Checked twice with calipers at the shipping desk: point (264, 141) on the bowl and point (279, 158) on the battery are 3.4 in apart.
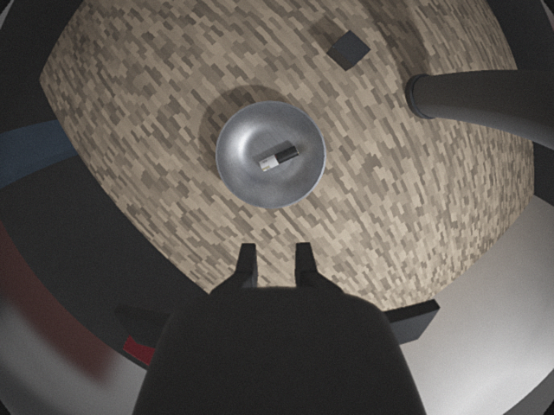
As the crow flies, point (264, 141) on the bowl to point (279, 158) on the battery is 3.4 in.
